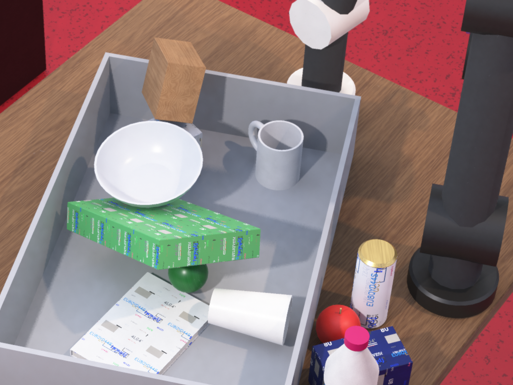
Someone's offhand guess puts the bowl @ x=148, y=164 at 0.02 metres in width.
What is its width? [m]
0.15 metres
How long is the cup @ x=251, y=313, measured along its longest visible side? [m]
0.11 metres
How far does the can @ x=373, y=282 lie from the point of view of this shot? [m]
2.12 metres
